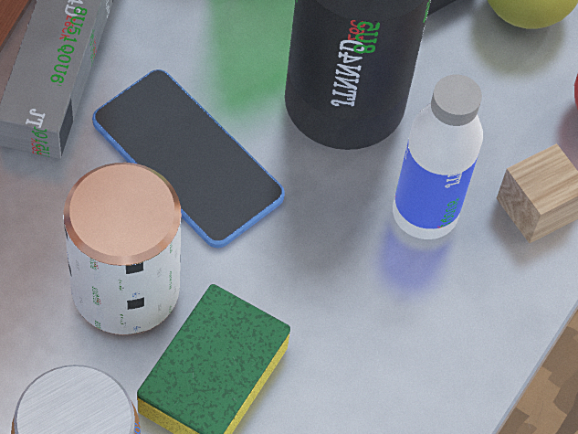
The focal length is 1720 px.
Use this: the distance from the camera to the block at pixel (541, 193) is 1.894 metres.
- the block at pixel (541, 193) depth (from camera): 1.894 metres
